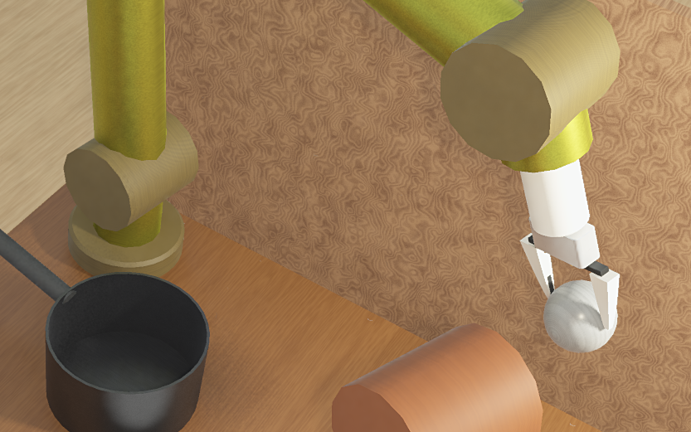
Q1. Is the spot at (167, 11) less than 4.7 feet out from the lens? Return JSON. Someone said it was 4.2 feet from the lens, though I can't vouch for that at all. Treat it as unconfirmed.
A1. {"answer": false}

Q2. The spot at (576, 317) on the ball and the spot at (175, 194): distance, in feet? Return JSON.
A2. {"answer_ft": 2.8}

